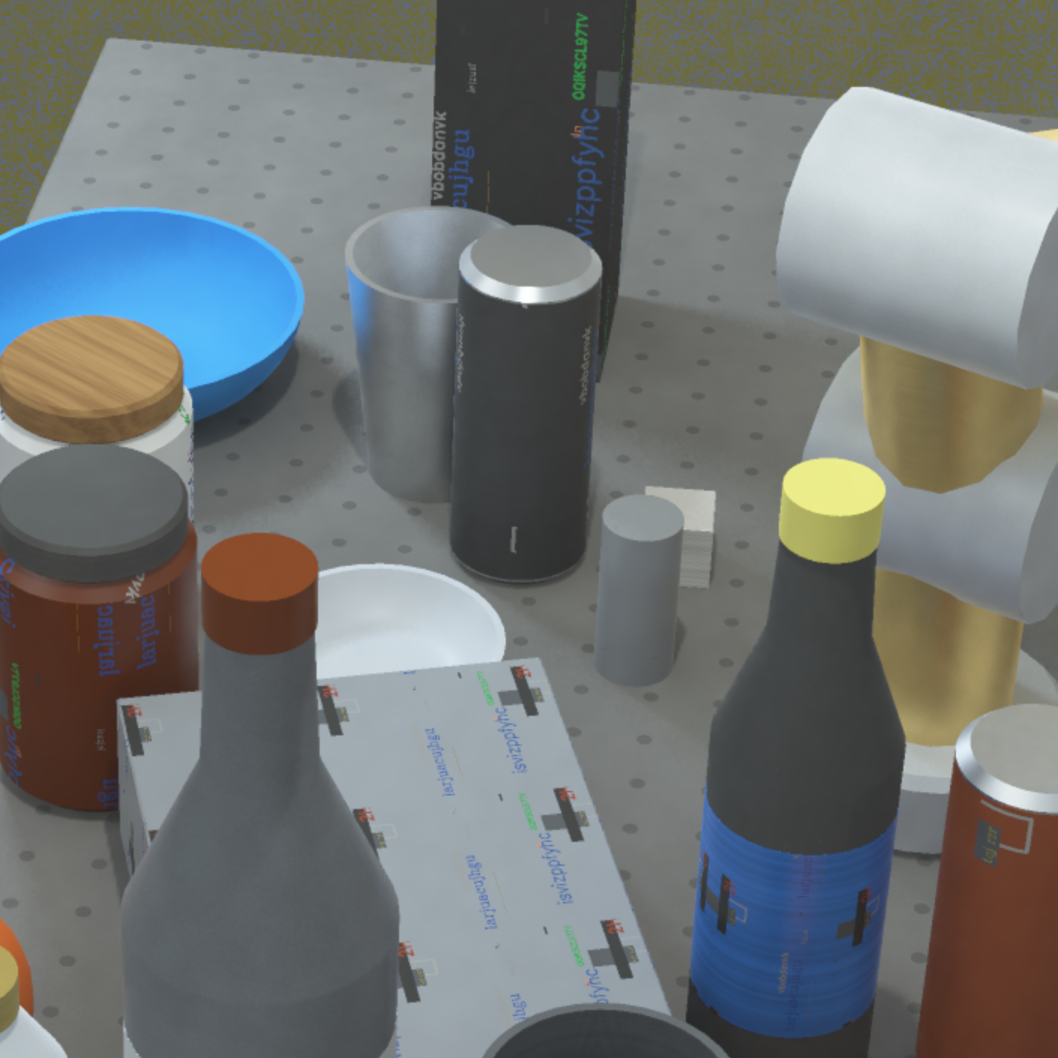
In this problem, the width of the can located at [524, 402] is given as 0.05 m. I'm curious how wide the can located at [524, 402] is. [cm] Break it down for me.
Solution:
Real span = 5.0 cm, as given
So the width is 5.0 cm.
